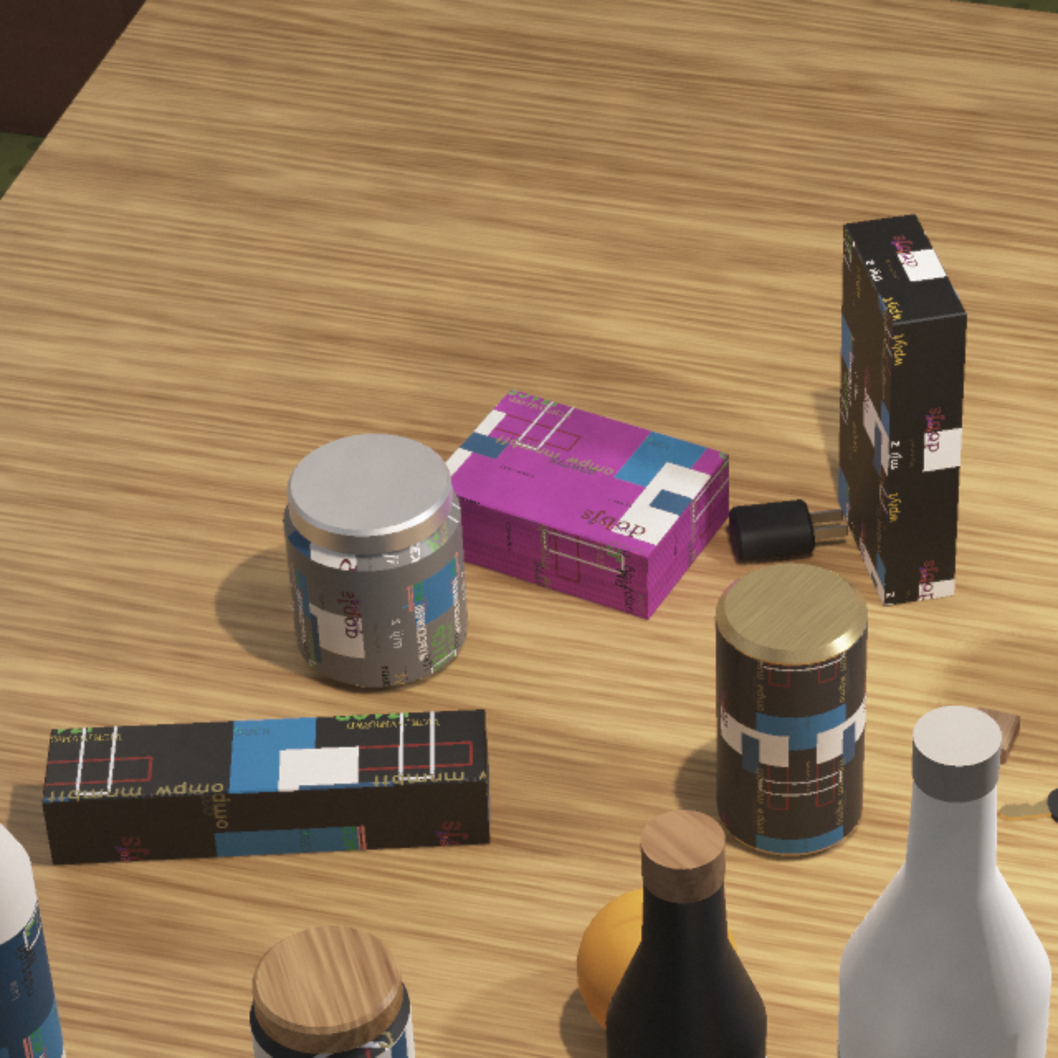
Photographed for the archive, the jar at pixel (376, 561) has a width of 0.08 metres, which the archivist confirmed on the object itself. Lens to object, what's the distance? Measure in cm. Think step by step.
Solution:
Physical size ≈ 8.0 cm (from the question)
Edges: (288, 570), (462, 551)
Apparent size = √((462 − 288)² + (570 − 551)²) = 175 px
Focal length ≈ 3490 px
Distance = focal length × physical size ÷ apparent size = 3490 × 8.0 ÷ 175 = 159.5 cm
